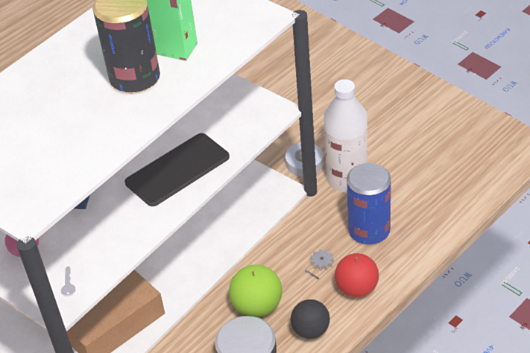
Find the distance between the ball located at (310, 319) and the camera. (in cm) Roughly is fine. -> ~159 cm
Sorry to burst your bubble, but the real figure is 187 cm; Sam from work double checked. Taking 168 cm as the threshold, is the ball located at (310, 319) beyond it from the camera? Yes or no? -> Yes
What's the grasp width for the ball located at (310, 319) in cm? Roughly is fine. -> ~6 cm
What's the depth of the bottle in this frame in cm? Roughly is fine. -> ~203 cm
